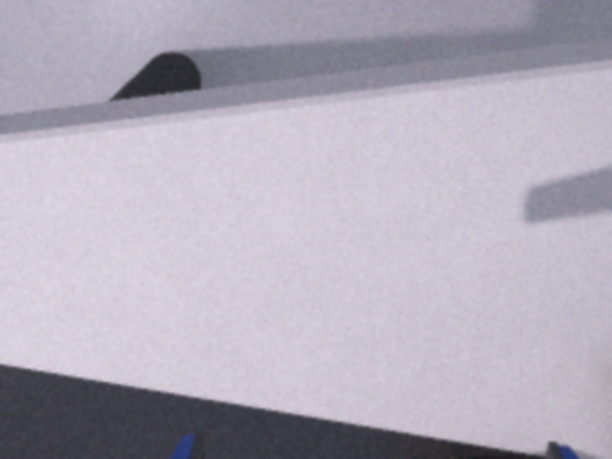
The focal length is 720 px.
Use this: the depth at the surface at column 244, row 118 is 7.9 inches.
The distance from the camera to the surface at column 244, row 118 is 7.9 inches.
